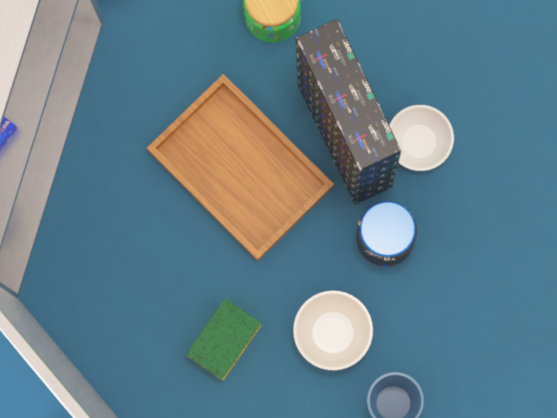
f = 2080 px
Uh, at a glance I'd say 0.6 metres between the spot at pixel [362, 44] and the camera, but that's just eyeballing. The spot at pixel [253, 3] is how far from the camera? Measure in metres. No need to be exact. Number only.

2.7

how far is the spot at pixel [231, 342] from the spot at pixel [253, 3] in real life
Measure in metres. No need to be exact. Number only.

0.4

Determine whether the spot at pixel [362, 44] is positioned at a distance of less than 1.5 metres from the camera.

No.

